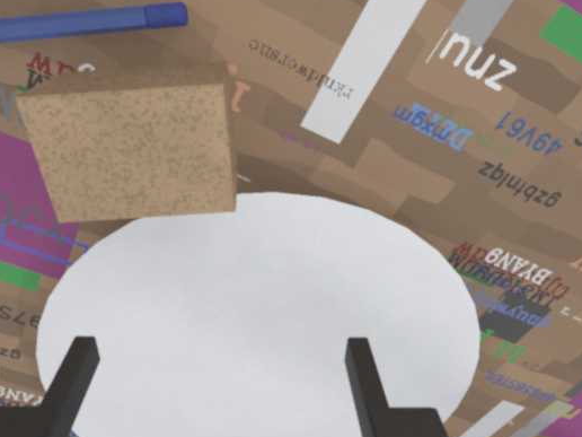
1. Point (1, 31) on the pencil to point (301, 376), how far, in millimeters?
Approx. 230 millimetres.
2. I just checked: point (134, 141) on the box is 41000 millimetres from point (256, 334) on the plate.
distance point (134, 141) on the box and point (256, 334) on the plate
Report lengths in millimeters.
That 41000 millimetres doesn't fit this picture. I'd estimate 140 millimetres.
